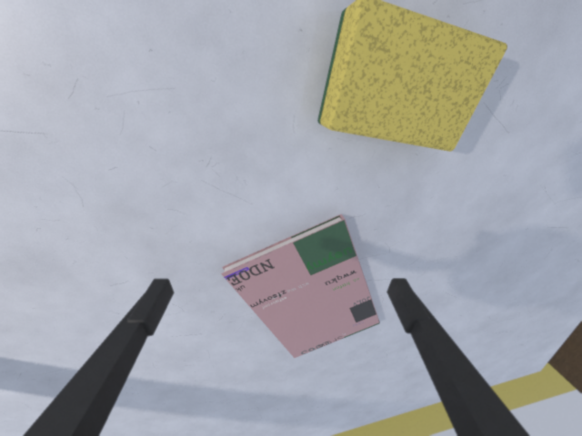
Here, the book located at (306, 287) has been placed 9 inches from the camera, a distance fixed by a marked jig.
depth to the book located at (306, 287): 9 inches
